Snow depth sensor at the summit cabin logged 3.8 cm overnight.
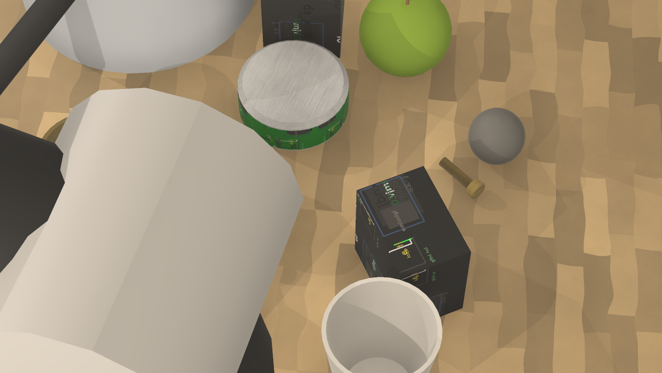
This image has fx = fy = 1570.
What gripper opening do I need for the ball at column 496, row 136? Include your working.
Depth ≈ 117.0 cm
Endpoints: (468, 136), (525, 136)
Apparent span = 525 − 468 = 57 px
True span = depth × apparent span / focal length = 117.0 × 57 / 1570 = 4.2 cm
